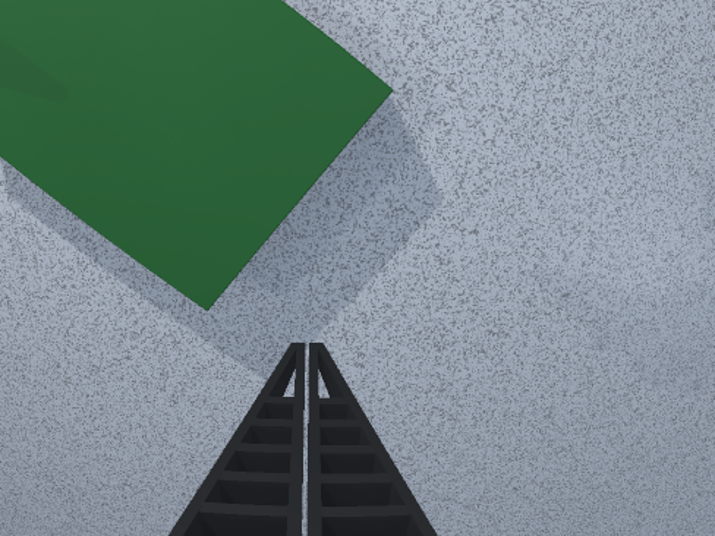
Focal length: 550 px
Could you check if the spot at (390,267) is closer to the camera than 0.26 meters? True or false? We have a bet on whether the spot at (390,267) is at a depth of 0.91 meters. False
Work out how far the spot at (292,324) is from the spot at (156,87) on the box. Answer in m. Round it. 0.17 meters
